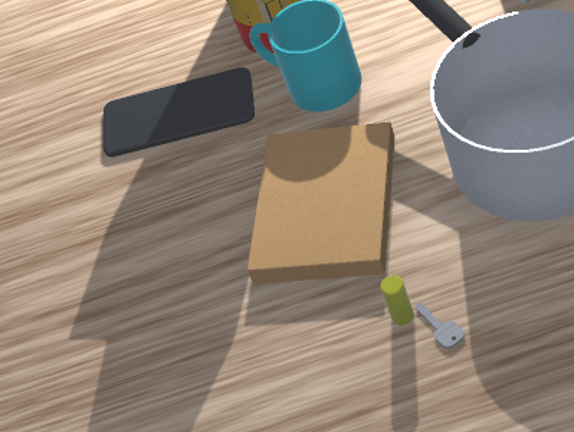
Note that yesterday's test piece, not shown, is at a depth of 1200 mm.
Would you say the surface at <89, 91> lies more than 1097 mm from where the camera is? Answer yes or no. Yes.
